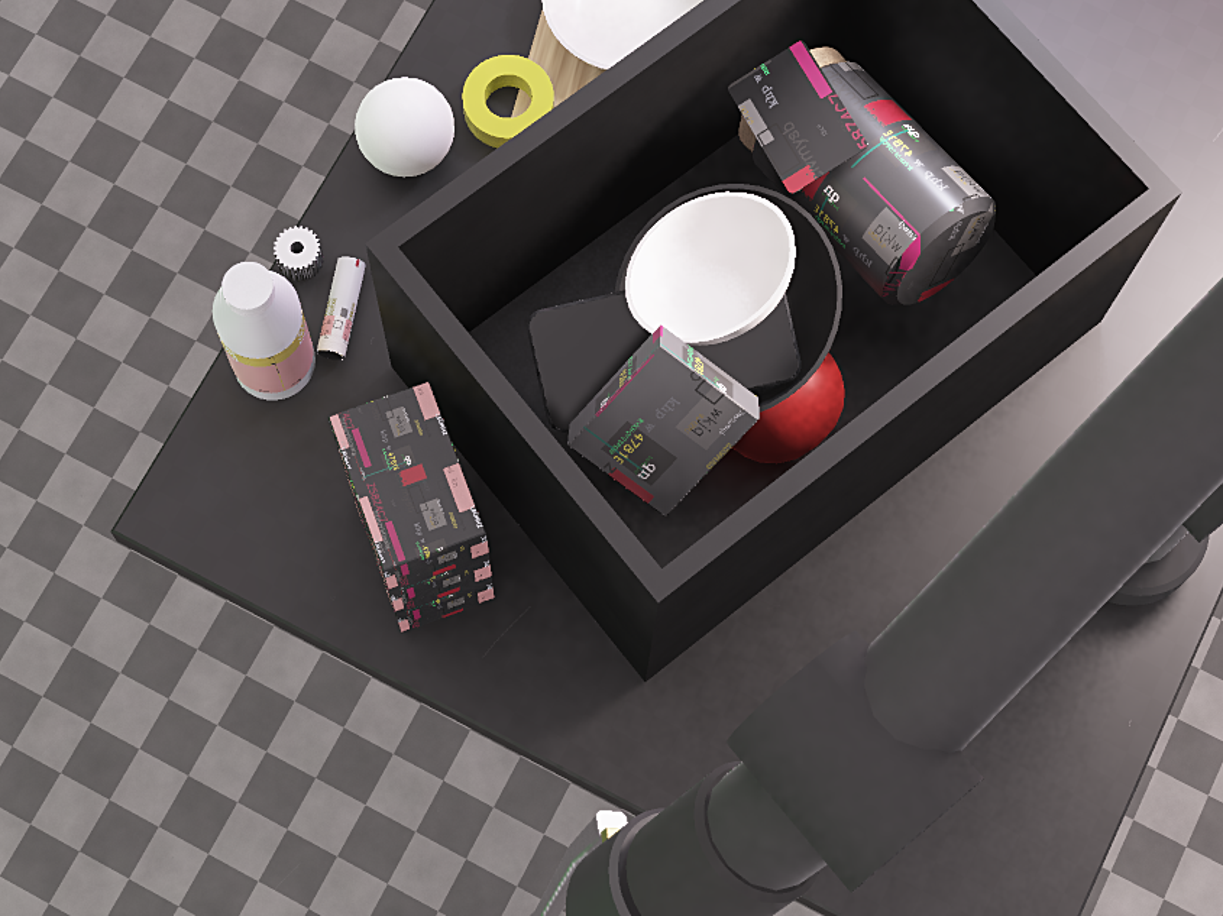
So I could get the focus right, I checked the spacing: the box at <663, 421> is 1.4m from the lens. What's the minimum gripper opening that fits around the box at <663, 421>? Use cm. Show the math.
Distance = 140.0 cm (from the question)
Endpoints: (612, 477), (714, 366)
Size in pixels = √((714 − 612)² + (477 − 366)²) = 151 px
Focal length ≈ 2430 px
Actual size = distance × size in pixels ÷ focal length = 140.0 × 151 ÷ 2430 = 8.7 cm
